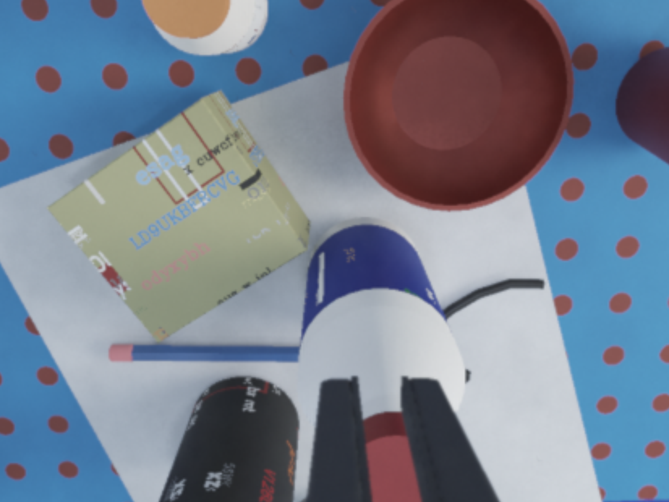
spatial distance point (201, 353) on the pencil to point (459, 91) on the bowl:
20.2 cm
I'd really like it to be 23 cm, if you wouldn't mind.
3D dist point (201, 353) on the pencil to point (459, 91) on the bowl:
20.2 cm
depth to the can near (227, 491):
27.4 cm
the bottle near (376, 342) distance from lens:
21.6 cm
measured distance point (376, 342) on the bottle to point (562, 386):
21.2 cm
